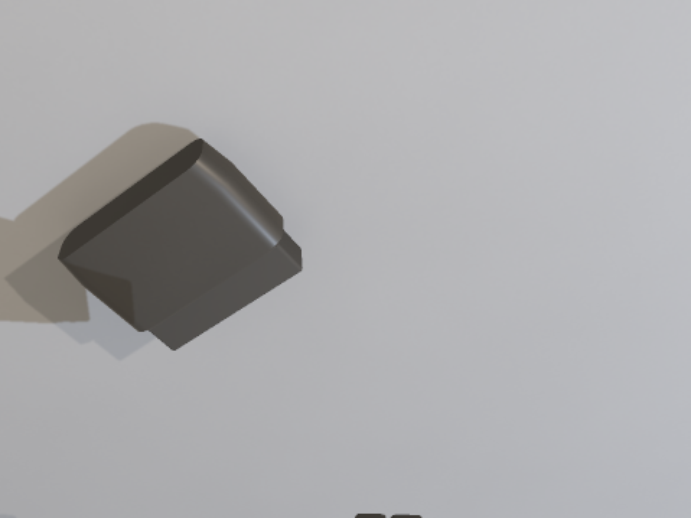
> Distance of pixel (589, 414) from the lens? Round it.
Maybe 17 centimeters.
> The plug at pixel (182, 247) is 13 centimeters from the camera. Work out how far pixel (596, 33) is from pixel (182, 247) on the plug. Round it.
It comes to 7 centimeters.
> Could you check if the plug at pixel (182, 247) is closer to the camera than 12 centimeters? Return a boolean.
false
